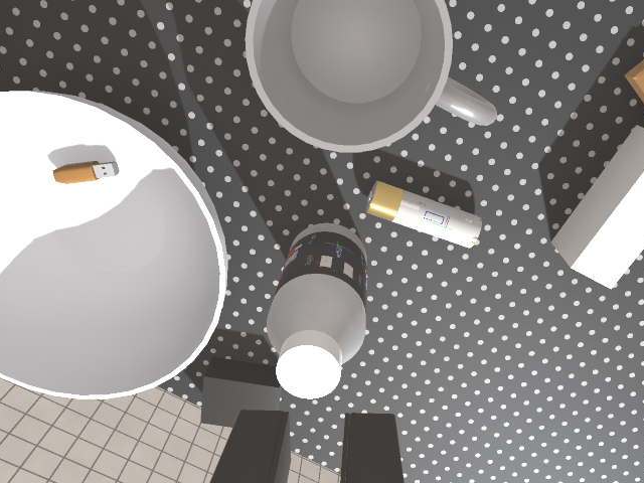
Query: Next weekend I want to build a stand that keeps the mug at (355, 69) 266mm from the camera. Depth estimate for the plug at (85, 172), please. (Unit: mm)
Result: 343mm
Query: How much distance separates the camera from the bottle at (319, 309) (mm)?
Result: 272mm
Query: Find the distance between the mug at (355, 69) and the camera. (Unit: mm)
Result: 318mm
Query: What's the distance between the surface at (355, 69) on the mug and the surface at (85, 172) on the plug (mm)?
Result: 173mm
